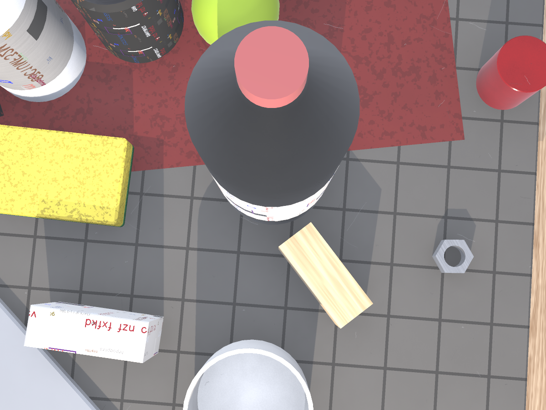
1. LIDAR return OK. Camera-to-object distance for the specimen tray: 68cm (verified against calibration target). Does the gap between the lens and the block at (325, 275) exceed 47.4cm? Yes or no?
Yes
